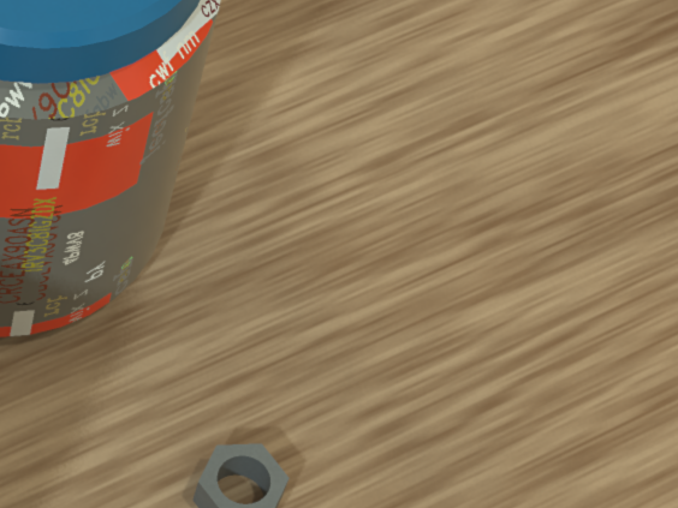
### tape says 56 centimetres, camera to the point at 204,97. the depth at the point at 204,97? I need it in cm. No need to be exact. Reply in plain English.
The point at 204,97 is at a depth of 56 centimetres.

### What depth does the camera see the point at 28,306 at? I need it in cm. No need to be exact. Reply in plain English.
The camera sees the point at 28,306 at a depth of 51 centimetres.

